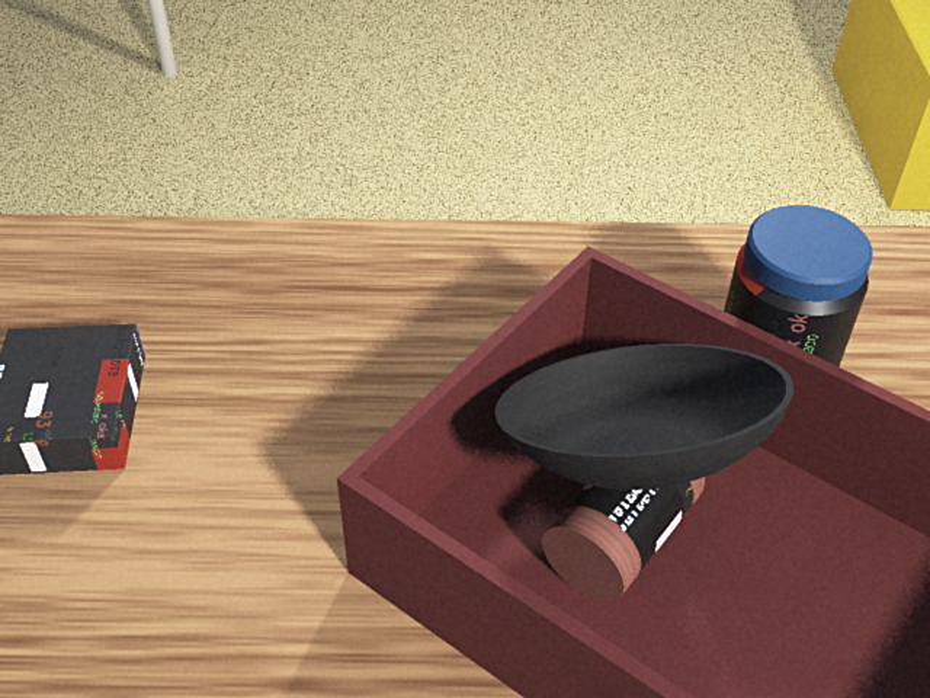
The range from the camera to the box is 0.58 m.
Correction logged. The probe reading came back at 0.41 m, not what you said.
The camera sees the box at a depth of 0.41 m.
